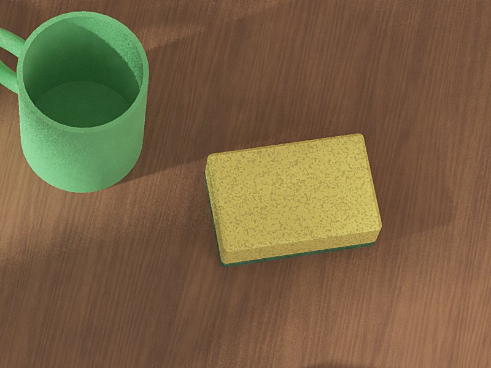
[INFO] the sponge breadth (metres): 0.07
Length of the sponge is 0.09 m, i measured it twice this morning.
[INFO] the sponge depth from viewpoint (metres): 1.16
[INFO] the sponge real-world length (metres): 0.09
